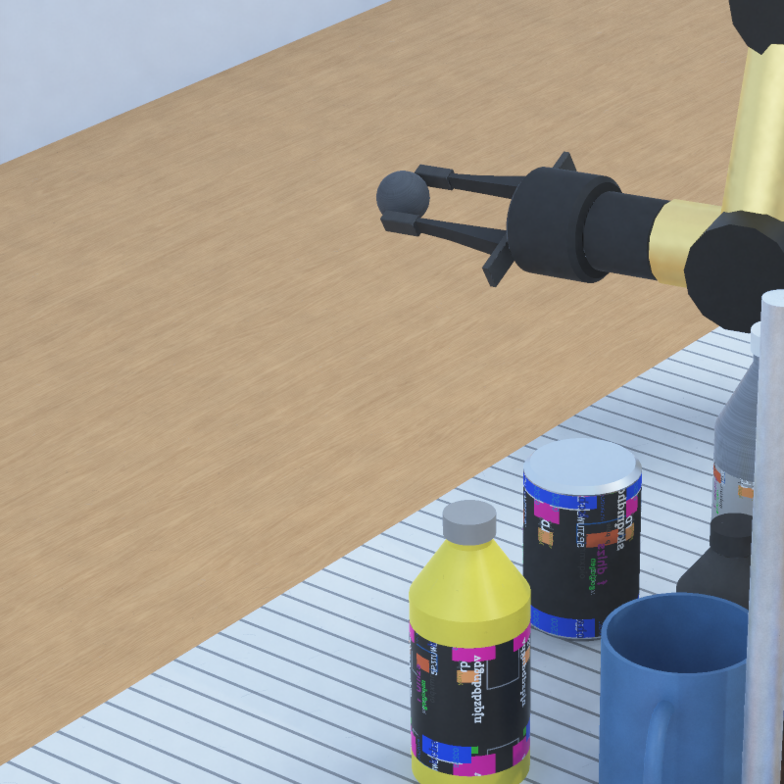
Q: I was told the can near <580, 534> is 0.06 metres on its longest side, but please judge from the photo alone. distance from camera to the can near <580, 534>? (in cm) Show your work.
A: True size ≈ 12.7 cm
Endpoints: (582, 438), (582, 640)
Size in pixels = 640 − 438 = 202 px
Focal length ≈ 2910 px
Distance = focal length × true size / size in pixels = 2910 × 12.7 / 202 = 183.0 cm
